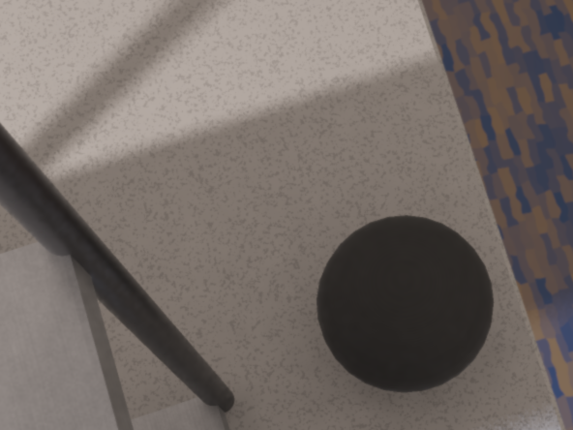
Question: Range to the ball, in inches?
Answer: Somewhere near 16.6 inches.

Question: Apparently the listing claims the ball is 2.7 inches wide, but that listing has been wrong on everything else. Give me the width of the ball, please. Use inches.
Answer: Probably around 2.5 inches.

